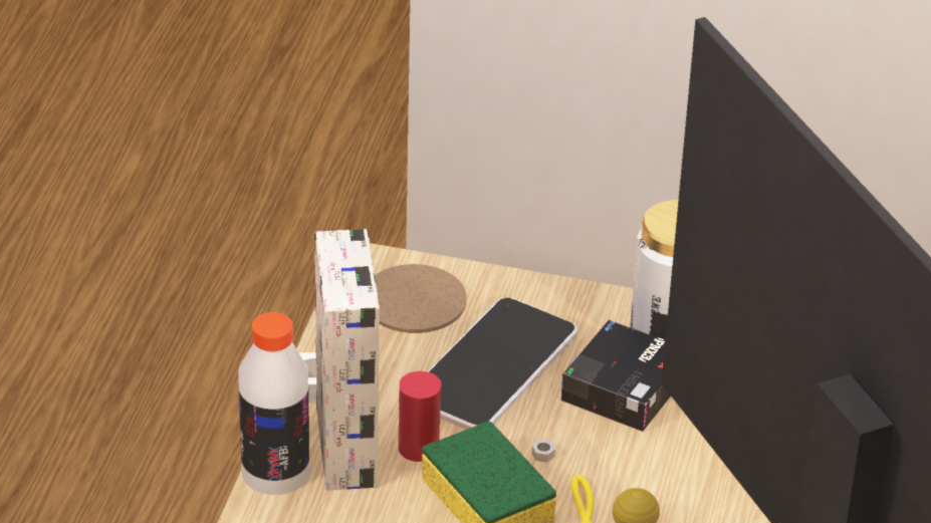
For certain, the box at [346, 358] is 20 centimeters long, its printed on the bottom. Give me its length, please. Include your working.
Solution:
True span = 20.0 cm (your figure)
There's nothing to calculate: the length is 20.0 cm.
